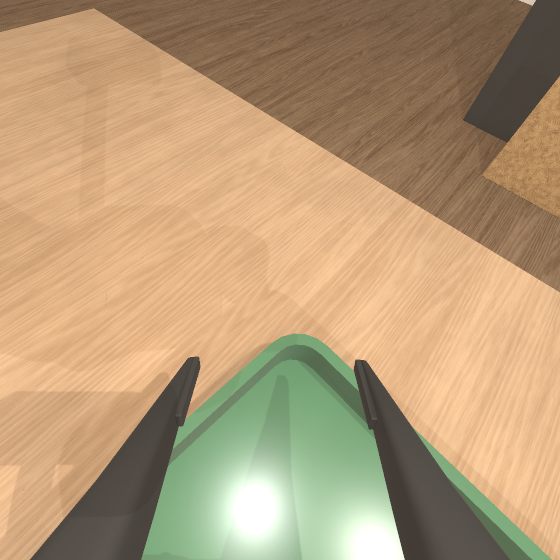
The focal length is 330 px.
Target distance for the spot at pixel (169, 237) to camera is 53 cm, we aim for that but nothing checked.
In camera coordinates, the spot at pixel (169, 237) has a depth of 24.9 cm.
